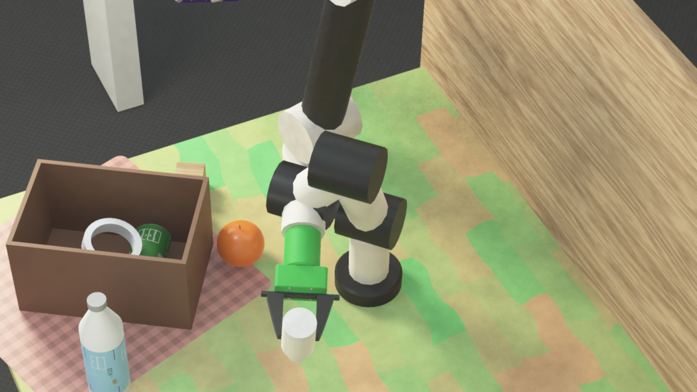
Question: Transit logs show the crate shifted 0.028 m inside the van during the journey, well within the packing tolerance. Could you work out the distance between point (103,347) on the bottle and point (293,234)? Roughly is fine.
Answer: 0.3 m

